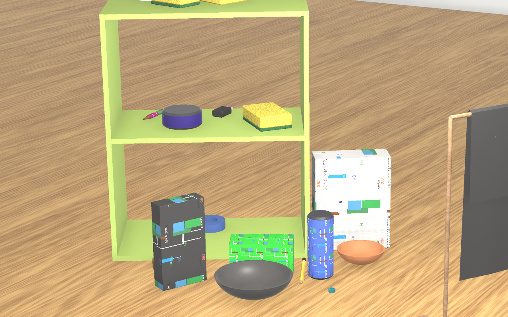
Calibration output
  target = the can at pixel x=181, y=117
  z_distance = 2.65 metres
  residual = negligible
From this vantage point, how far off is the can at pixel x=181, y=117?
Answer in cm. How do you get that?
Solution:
Distance = 265.0 cm (from the question)
Answer: 265.0 cm
